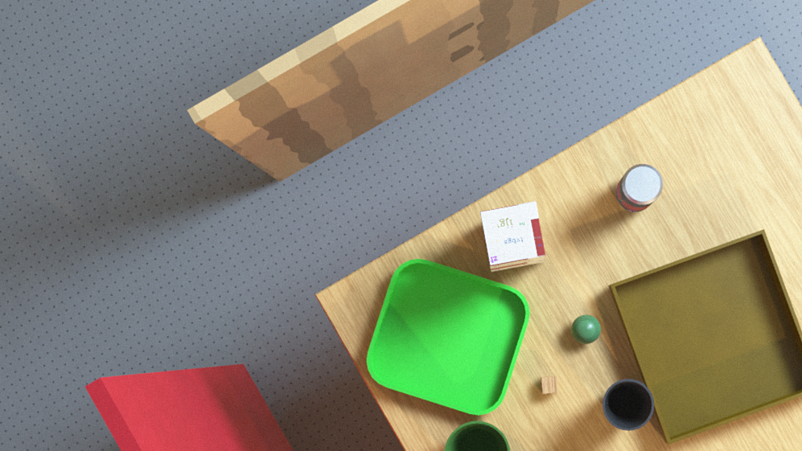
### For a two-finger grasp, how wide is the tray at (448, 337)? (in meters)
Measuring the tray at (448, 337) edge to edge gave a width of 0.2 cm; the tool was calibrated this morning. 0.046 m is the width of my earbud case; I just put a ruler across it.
That 0.2 cm doesn't fit this picture. I'd estimate 0.2 m.

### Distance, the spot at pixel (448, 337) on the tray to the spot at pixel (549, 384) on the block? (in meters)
approx. 0.15 m

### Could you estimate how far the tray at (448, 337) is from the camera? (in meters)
approx. 2.3 m

